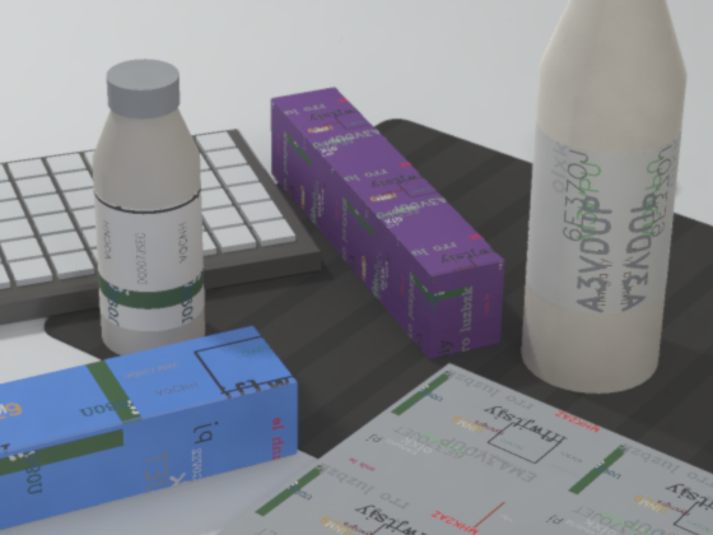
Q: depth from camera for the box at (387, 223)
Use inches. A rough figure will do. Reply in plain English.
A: The depth of the box at (387, 223) is 37 inches.
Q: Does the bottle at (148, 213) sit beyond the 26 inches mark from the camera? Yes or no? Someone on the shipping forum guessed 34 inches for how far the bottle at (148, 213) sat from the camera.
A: yes
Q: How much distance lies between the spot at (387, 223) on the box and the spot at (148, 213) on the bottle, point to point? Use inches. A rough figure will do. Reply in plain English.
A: Measured in 3D, the distance from the spot at (387, 223) on the box to the spot at (148, 213) on the bottle is 5 inches.
